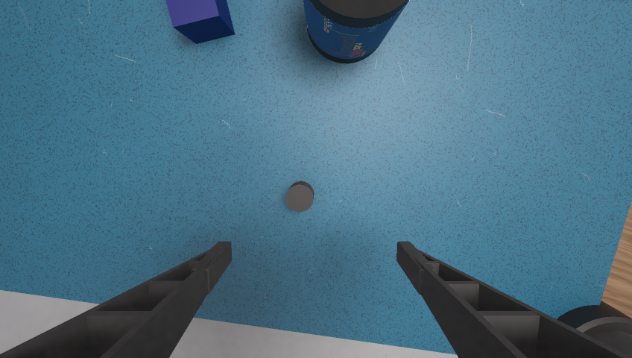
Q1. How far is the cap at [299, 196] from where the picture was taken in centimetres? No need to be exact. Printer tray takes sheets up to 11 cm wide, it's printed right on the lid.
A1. Its depth is about 23 cm.

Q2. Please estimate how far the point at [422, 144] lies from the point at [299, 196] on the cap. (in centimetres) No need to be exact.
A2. Around 11 cm, point to point.

